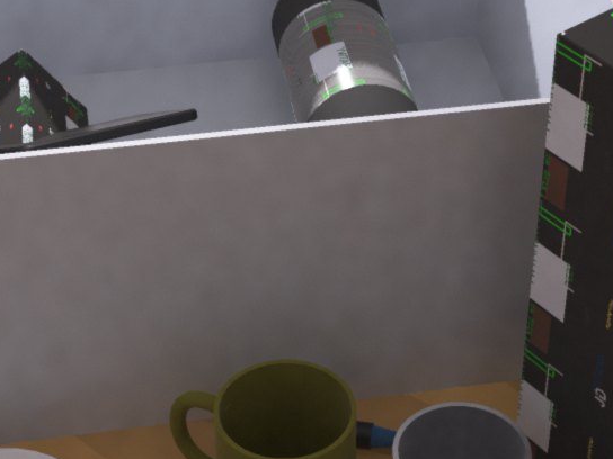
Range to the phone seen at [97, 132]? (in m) I'd say 1.117 metres.
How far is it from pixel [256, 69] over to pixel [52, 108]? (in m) My estimate is 0.223 metres.
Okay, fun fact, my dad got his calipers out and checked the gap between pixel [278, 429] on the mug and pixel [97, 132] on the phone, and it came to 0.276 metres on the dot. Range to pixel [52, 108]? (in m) 1.302 metres from the camera.
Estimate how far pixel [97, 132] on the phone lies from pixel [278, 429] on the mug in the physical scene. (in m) 0.276 metres
